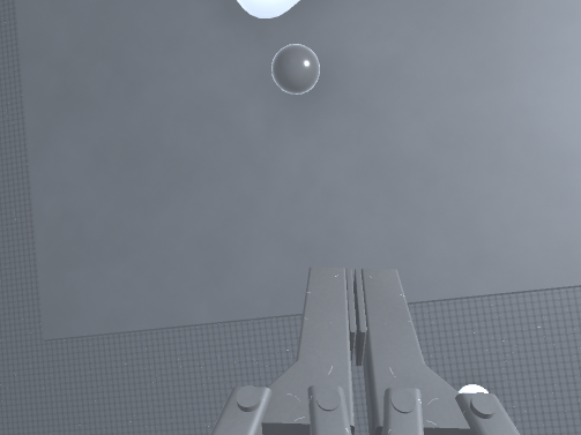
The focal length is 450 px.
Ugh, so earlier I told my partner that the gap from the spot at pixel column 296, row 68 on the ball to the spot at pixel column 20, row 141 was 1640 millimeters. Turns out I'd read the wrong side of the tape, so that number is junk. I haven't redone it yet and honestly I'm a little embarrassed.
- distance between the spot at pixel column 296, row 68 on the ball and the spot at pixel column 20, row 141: 1343 millimeters
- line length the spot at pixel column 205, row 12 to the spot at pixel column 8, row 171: 1264 millimeters
